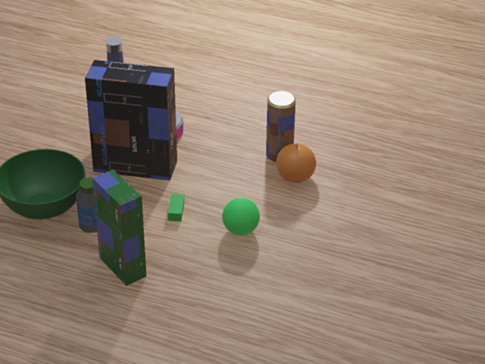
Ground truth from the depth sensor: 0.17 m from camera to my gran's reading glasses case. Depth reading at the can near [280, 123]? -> 2.2 m
